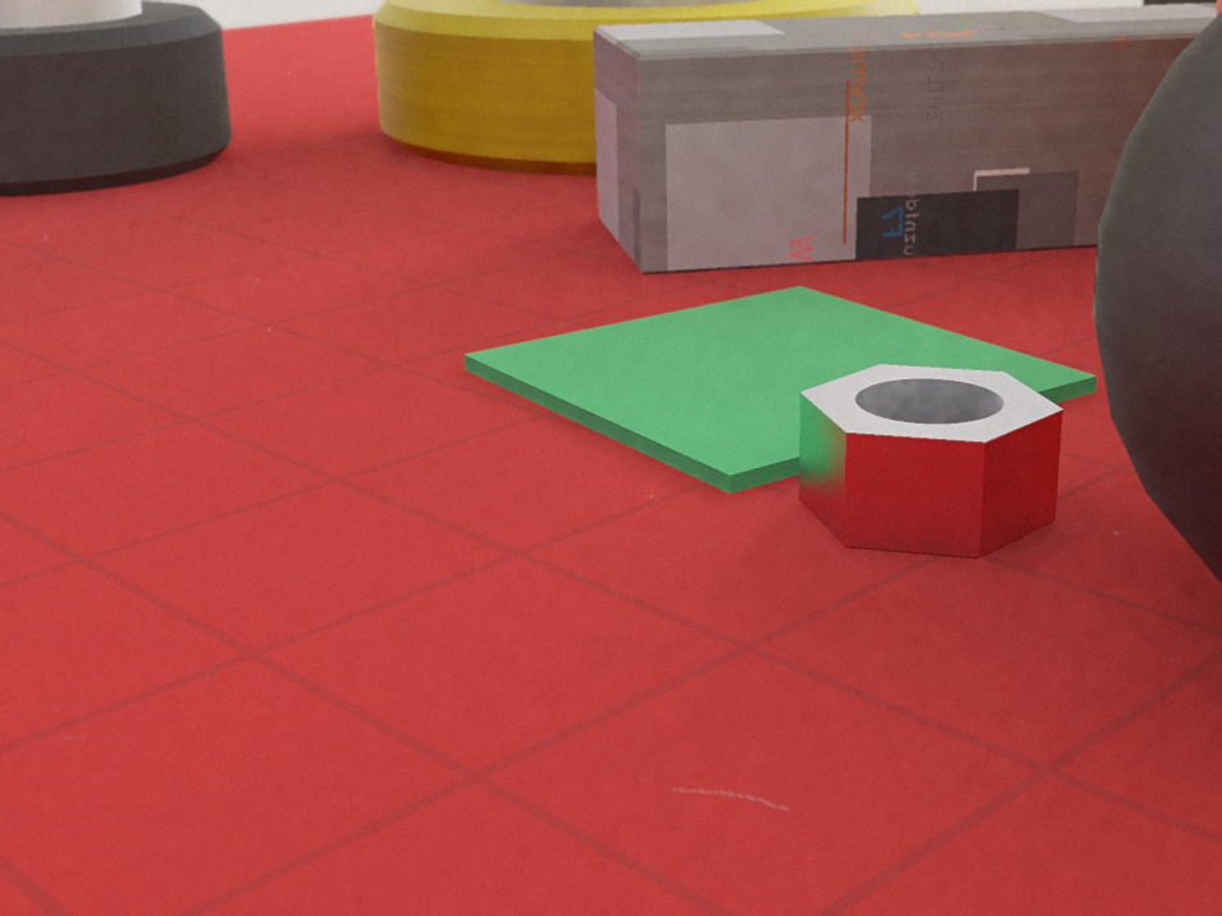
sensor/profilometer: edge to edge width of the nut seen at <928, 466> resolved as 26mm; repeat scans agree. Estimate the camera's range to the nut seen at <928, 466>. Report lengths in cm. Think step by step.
True size ≈ 2.6 cm (as stated)
Edge pixels: (800, 453), (1057, 469)
Size in pixels = √((1057 − 800)² + (469 − 453)²) = 257 px
Focal length ≈ 1750 px
Depth = focal length × true size ÷ size in pixels = 1750 × 2.6 ÷ 257 = 17.7 cm
